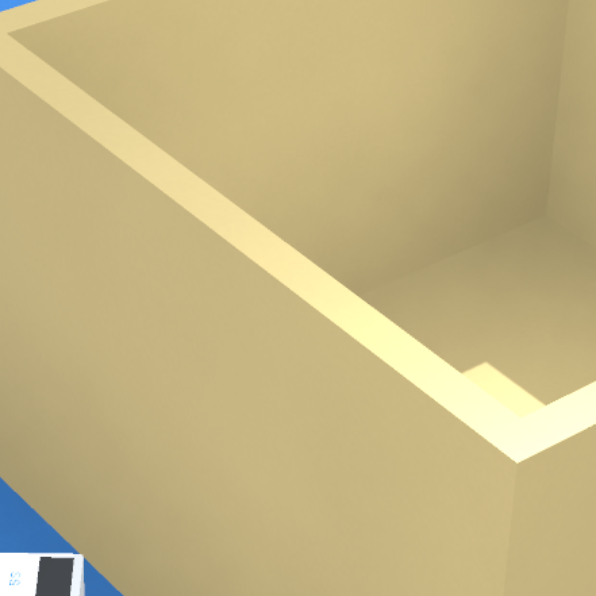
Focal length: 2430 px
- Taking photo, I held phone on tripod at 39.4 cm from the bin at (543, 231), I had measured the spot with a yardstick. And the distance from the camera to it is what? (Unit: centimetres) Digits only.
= 39.4
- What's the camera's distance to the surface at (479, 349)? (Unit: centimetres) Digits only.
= 36.7
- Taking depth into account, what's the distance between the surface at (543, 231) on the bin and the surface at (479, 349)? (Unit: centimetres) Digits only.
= 3.5
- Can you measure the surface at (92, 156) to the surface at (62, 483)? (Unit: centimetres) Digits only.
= 5.7
